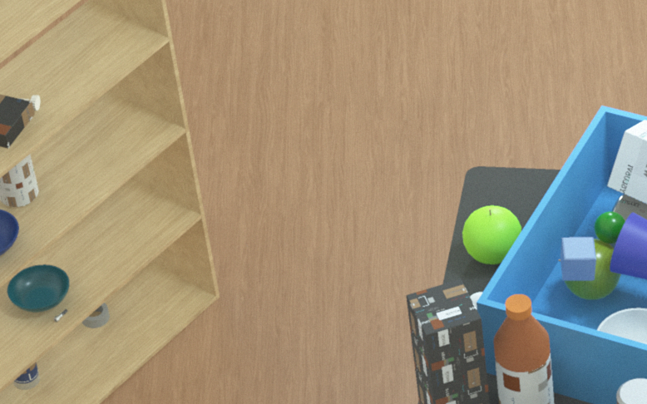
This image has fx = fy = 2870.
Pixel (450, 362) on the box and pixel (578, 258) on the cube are 0.8 feet apart.
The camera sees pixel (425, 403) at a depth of 11.2 feet.
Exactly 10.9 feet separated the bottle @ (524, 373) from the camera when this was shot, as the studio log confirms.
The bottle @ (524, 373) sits 10.9 feet from the camera.
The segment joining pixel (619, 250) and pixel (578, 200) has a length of 0.6 feet.
